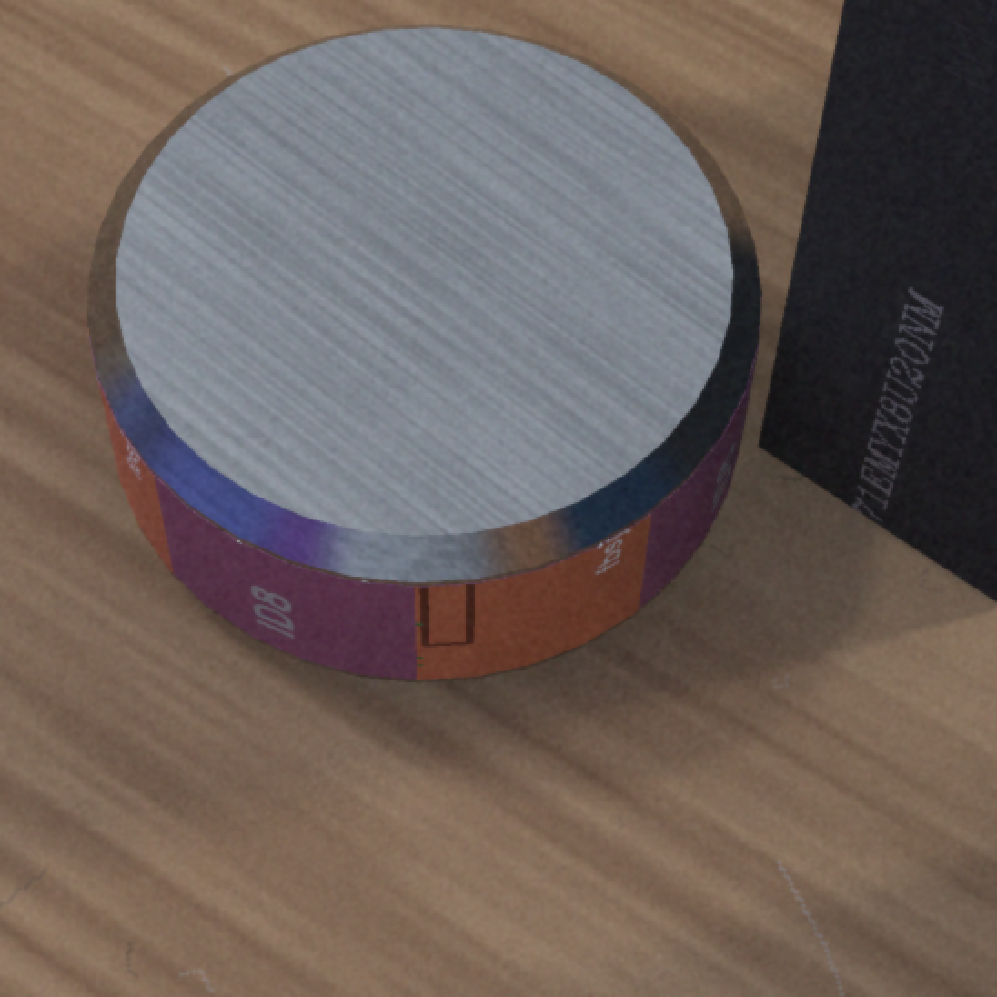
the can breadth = 83 mm
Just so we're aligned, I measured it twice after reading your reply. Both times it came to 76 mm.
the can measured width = 76 mm
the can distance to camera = 292 mm
